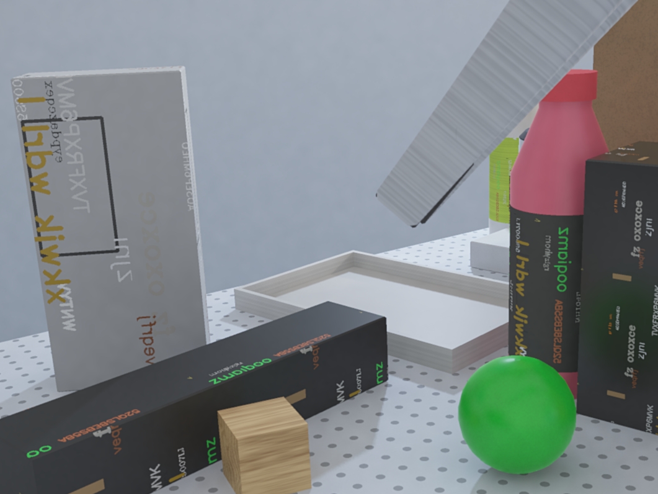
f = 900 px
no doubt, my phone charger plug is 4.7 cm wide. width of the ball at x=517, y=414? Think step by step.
Distance ≈ 38.1 cm
Opposite edges: (458, 414), (575, 414)
Size in pixels = 575 − 458 = 117 px
Real size = distance × size in pixels ÷ focal length = 38.1 × 117 ÷ 900 = 5.0 cm
